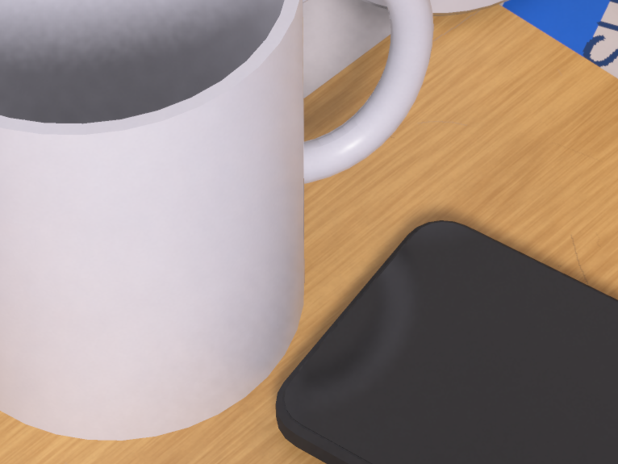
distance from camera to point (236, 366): 463 millimetres
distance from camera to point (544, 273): 488 millimetres
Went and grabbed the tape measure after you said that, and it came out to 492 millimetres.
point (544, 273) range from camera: 492 millimetres
